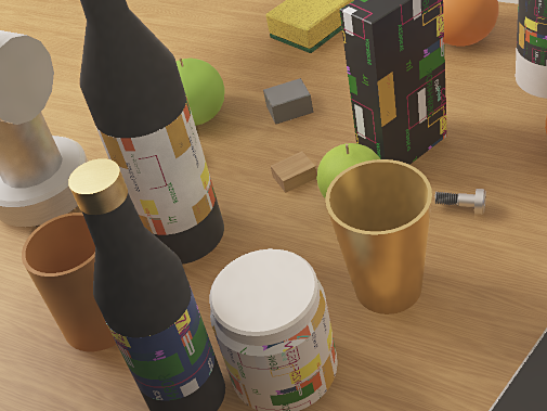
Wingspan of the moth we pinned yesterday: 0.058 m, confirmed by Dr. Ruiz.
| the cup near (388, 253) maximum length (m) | 0.121 |
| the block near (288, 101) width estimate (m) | 0.046 |
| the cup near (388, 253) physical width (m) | 0.071 |
